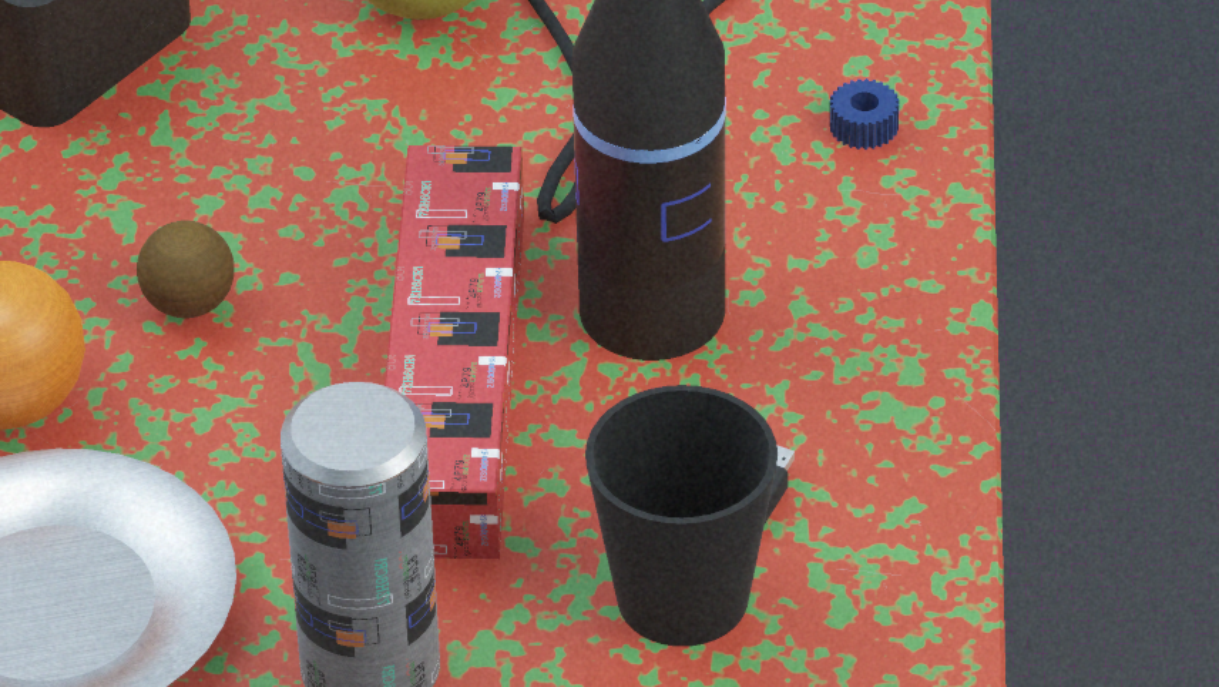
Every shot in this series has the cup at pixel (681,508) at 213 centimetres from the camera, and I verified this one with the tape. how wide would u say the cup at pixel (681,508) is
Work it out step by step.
Depth ≈ 213.0 cm (as stated)
Edges: (594, 497), (762, 531)
Size in pixels = √((762 − 594)² + (531 − 497)²) = 171 px
Focal length ≈ 4990 px
Actual size = depth × size in pixels ÷ focal length = 213.0 × 171 ÷ 4990 = 7.3 cm
